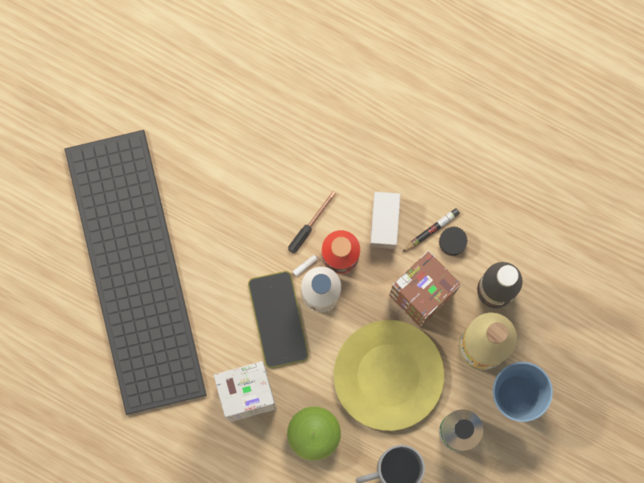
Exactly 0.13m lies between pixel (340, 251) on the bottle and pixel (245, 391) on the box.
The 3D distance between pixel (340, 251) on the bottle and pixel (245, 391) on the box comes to 0.13m.
